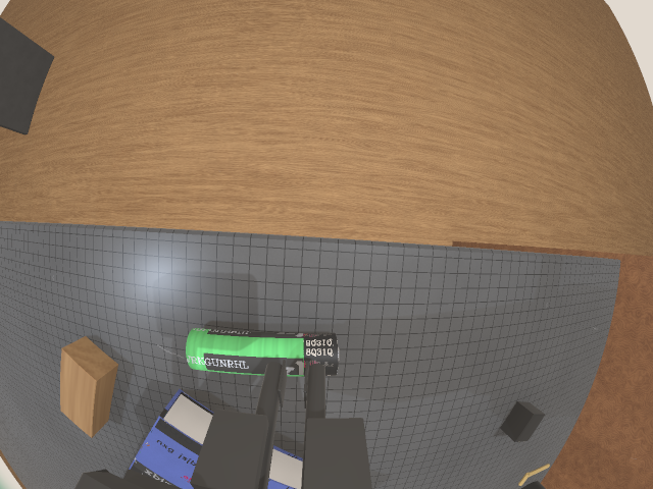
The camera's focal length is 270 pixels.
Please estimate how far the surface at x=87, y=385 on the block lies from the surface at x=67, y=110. Approximately 1543 millimetres.
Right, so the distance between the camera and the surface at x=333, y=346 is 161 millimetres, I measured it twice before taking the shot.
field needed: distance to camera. It's 161 millimetres away.
